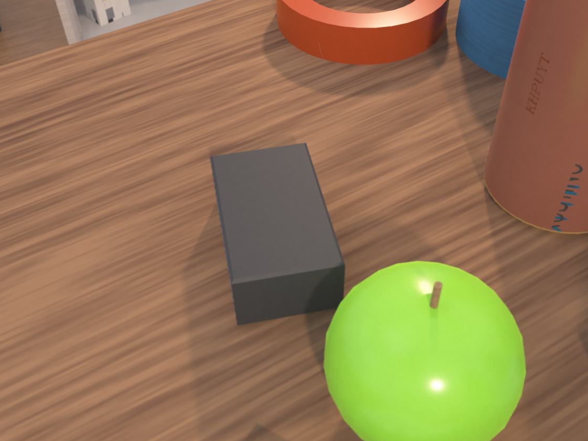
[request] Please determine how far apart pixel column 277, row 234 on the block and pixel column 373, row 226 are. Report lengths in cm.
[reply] About 6 cm, straight-line.
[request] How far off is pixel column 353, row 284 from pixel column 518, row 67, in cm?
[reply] Around 10.9 cm.
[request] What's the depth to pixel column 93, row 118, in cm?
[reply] Maybe 36.6 cm.
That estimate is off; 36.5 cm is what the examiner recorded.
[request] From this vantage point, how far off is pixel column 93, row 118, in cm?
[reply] The stated value is 36.5 cm.
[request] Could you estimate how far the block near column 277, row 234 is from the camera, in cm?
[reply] 26.6 cm.
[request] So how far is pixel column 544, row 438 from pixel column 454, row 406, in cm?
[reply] 6.4 cm
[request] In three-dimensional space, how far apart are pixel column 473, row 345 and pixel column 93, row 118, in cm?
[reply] Straight line: 24.9 cm.
